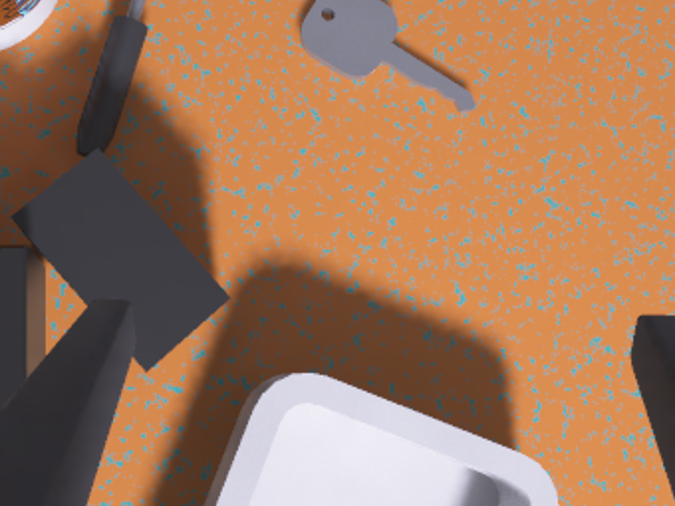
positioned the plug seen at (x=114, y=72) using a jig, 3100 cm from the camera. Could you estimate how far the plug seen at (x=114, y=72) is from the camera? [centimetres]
I think there's been a mix-up: it looks like 27 cm, not 3100 cm.
